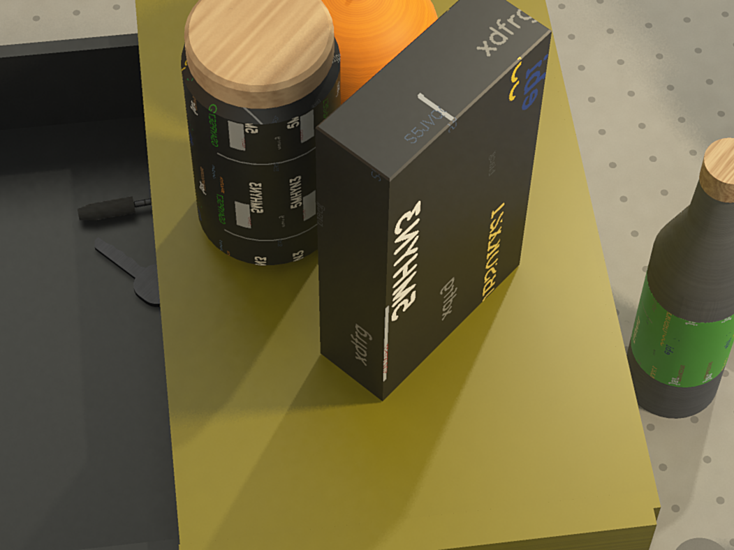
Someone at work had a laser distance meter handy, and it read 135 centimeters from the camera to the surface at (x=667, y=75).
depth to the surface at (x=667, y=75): 135 centimeters
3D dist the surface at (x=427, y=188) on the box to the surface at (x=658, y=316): 40 centimeters
